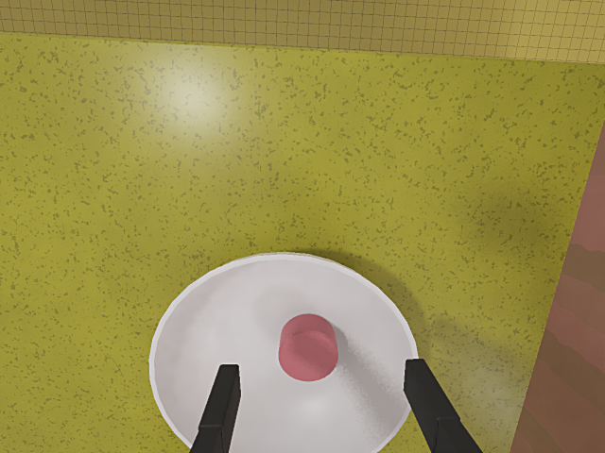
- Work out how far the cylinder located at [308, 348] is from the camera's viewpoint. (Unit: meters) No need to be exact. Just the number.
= 0.2
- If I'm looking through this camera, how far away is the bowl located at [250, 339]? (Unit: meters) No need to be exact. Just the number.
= 0.23
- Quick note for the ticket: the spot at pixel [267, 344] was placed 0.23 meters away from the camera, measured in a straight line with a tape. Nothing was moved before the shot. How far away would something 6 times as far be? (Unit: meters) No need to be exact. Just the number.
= 1.38
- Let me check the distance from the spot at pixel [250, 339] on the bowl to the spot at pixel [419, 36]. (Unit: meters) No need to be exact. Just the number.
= 0.84
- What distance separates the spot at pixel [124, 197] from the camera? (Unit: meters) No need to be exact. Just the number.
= 0.21
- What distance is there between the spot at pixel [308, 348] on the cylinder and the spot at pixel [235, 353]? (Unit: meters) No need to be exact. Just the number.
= 0.06
